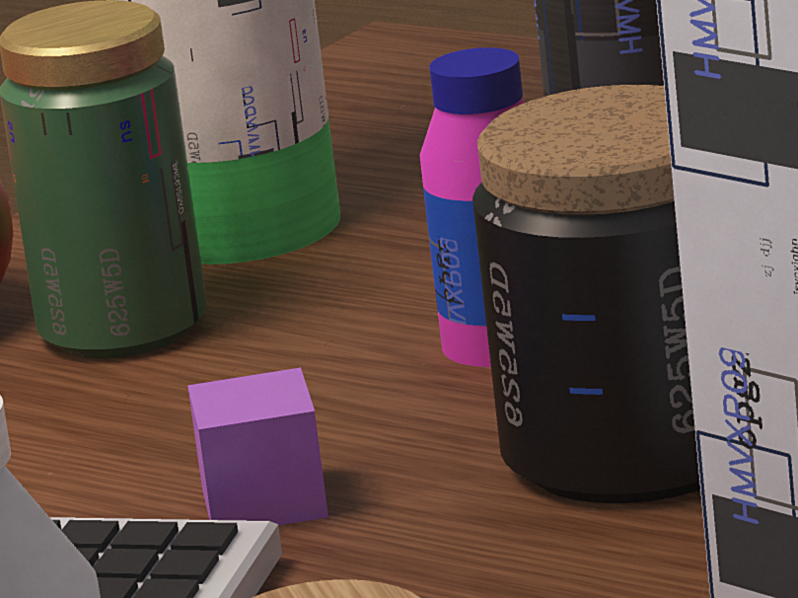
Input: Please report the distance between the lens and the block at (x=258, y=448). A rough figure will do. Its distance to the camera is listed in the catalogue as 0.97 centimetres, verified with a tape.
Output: 0.97 centimetres can't be right. It looks like about 115 centimetres.
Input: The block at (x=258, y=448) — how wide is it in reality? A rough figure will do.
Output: Roughly 4 centimetres.
